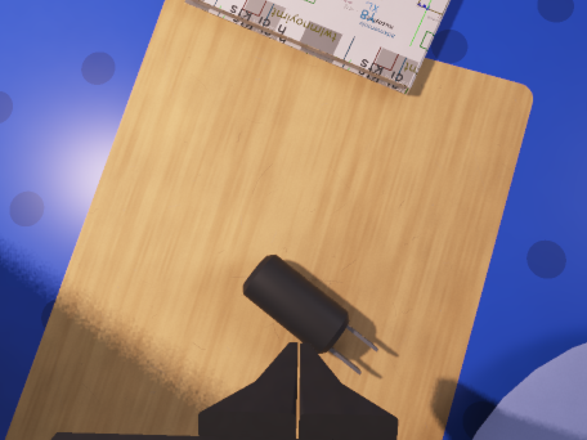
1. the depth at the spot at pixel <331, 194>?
Roughly 20.9 cm.
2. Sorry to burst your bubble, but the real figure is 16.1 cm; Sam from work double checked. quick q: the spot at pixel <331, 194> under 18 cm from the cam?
Yep.
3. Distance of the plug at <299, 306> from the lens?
Depth: 13.7 cm.
